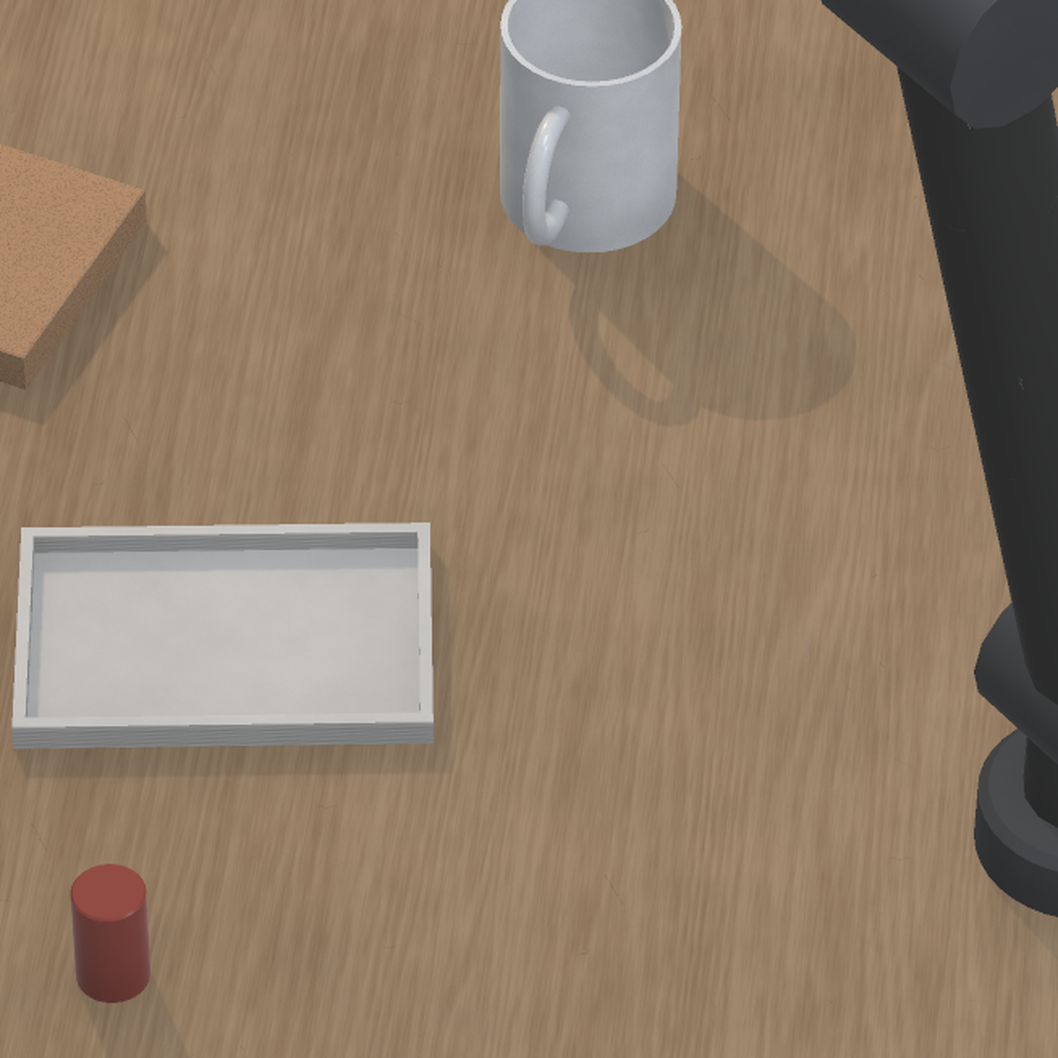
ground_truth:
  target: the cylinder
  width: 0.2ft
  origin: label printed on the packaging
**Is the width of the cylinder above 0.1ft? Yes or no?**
Yes.

